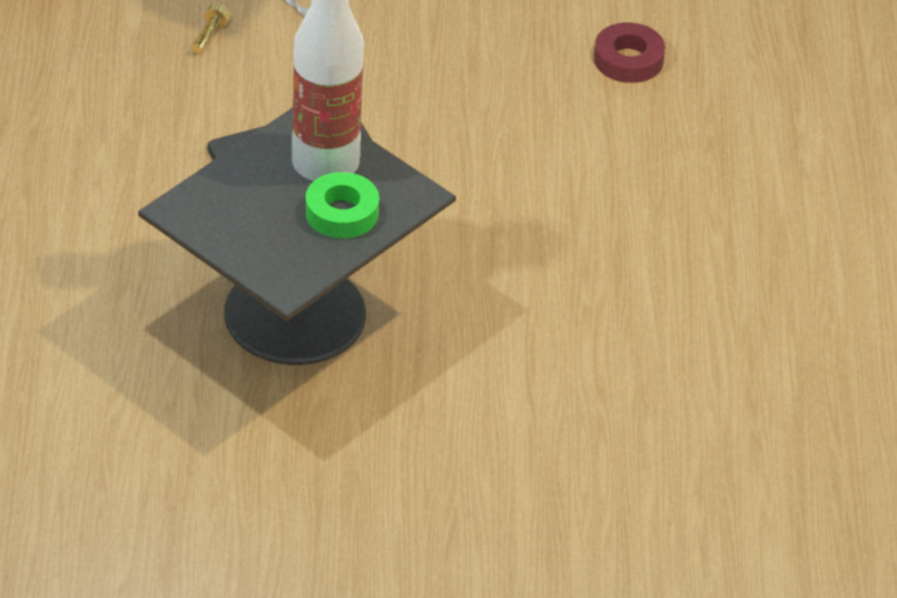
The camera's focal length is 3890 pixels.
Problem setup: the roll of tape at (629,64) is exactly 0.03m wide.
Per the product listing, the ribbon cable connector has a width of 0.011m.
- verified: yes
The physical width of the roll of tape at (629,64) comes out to 0.03m.
